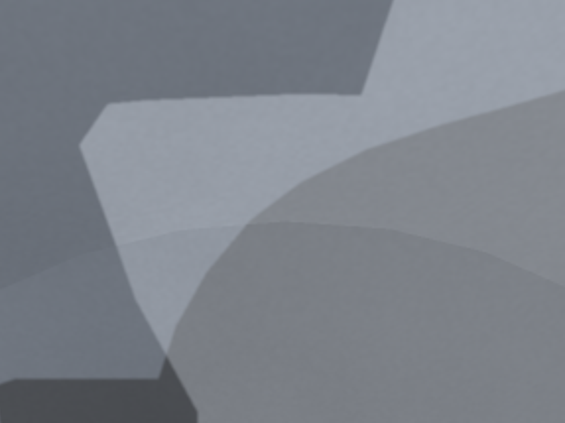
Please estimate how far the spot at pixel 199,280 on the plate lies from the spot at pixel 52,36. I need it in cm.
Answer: ~3 centimetres
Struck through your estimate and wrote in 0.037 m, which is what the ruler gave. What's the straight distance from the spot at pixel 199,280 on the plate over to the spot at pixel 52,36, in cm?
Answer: 3.7 centimetres
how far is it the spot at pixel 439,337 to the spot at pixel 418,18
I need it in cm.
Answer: ~4.6 centimetres
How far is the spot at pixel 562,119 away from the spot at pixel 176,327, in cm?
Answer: ~5.1 centimetres
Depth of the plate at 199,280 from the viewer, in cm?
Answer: ~10.2 centimetres
